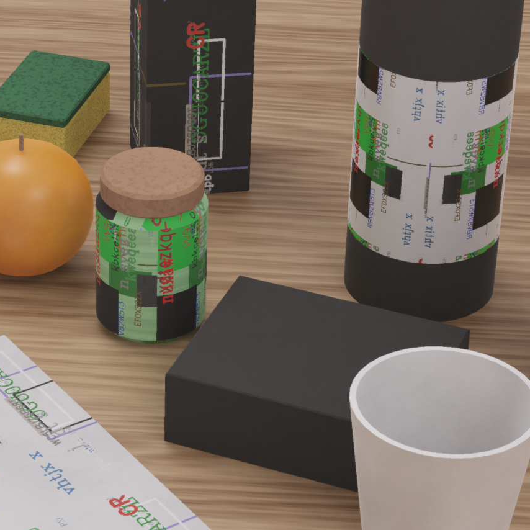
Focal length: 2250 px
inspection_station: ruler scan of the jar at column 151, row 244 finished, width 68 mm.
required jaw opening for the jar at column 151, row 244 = 68 mm
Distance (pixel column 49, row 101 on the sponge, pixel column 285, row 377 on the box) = 381 mm
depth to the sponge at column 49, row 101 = 1589 mm
